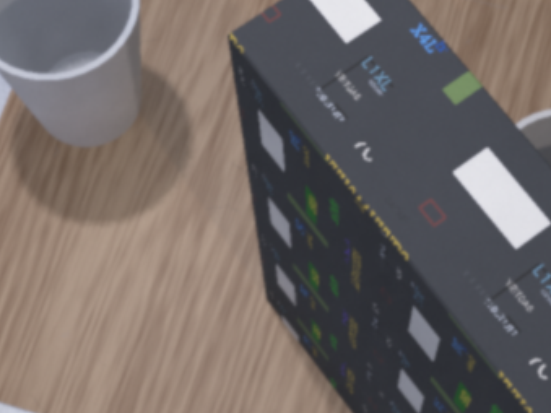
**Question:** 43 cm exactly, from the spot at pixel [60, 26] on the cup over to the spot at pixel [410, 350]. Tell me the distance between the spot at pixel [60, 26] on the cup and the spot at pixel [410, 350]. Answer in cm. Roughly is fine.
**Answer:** 43 cm

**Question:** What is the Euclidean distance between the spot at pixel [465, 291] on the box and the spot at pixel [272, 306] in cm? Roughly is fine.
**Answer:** 41 cm

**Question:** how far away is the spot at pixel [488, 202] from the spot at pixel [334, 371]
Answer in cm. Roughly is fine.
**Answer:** 35 cm

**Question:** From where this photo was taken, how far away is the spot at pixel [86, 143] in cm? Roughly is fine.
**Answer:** 101 cm

